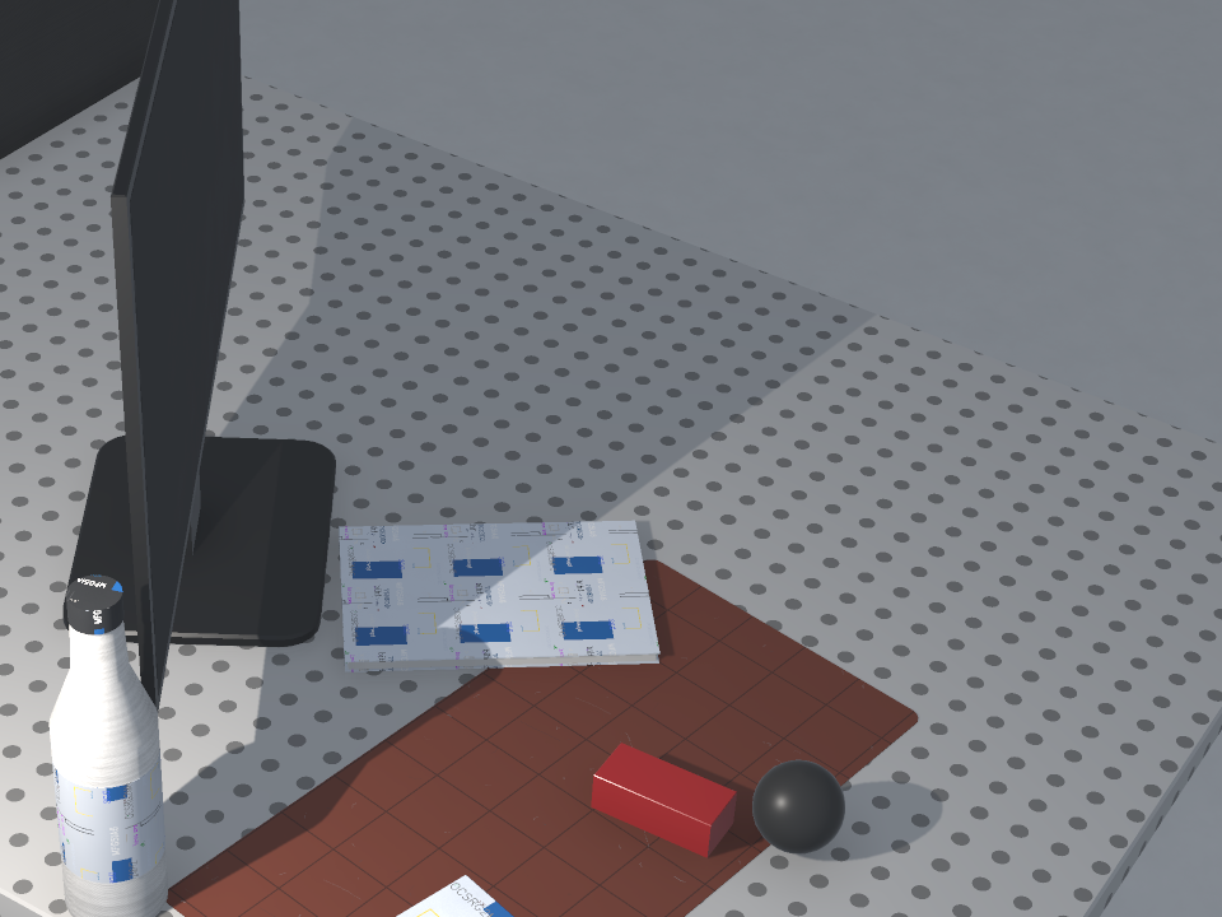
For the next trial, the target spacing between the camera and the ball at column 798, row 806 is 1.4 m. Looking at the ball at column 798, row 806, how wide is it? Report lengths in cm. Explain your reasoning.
Depth ≈ 160.0 cm
Edges: (767, 775), (832, 840)
Span in the image = √((832 - 767)² + (840 - 775)²) = 92 px
Focal length ≈ 2650 px
Actual span = depth · span in the image / focal length = 160.0 · 92 / 2650 = 5.6 cm
